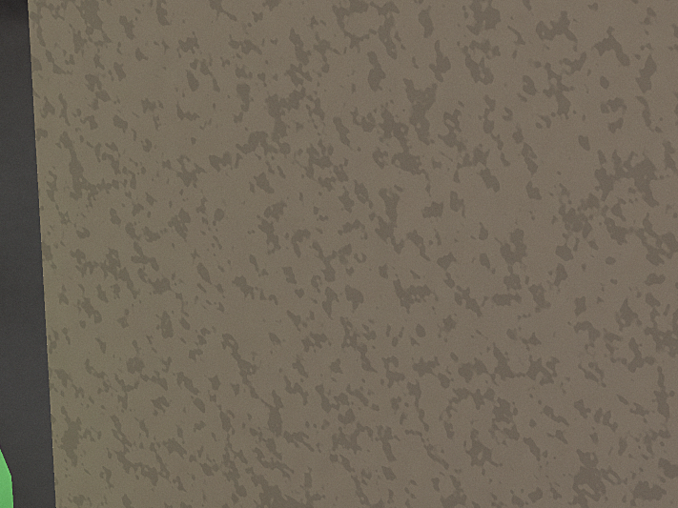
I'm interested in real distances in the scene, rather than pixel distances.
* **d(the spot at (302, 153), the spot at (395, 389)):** 1.4in
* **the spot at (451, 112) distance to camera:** 12.8in
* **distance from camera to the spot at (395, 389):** 13.8in
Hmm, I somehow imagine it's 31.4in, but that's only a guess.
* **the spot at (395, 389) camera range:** 13.8in
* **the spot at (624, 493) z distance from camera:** 13in
